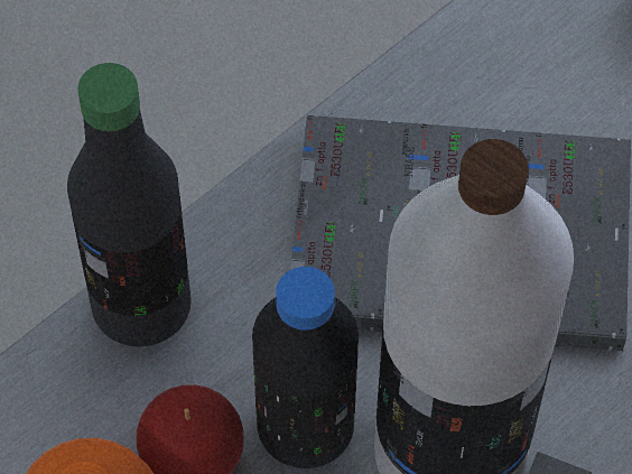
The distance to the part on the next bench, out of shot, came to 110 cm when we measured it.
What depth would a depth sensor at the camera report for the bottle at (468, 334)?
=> Maybe 95 cm.
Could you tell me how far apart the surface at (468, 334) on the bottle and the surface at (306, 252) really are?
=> My estimate is 28 cm.
